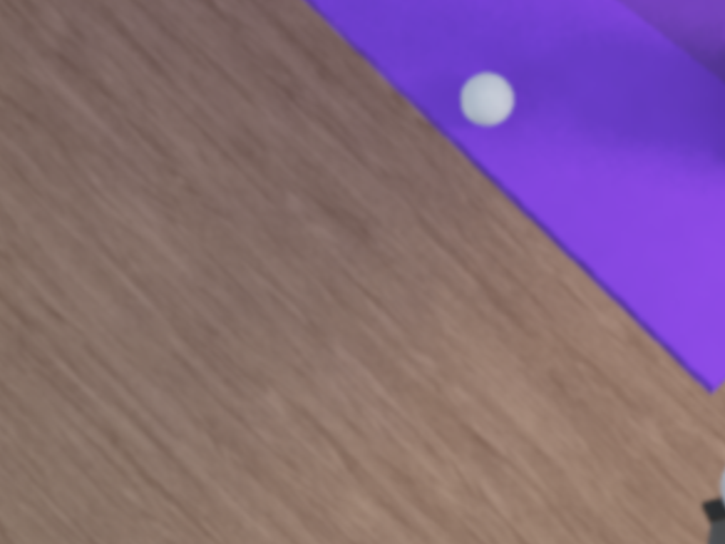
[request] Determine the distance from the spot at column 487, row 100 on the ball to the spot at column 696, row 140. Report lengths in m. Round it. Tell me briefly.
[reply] About 0.2 m.
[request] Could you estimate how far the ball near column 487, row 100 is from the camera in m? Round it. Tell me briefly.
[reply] Depth: 2.6 m.
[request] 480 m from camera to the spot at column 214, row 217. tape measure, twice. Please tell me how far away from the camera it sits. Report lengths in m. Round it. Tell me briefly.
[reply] It looks closer to 3.5 m, so I'd double-check that 480 m.
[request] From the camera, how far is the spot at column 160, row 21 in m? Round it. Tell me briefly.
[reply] I'd estimate 3.5 m.
